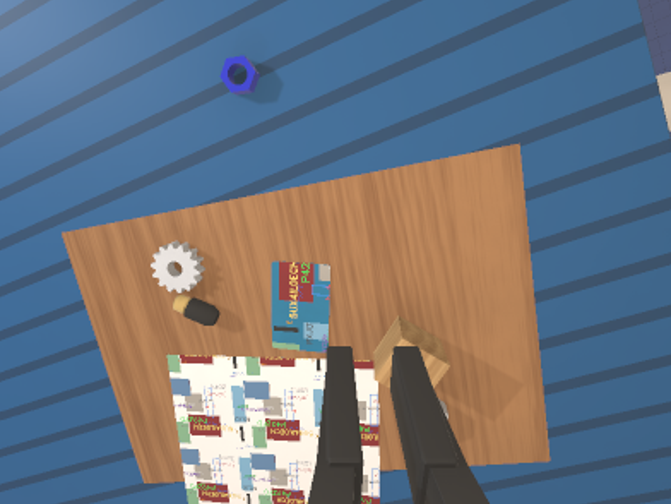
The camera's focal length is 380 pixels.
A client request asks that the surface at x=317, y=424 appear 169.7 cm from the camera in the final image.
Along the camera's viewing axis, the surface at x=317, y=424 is 37.8 cm out.
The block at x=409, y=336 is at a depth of 31.2 cm.
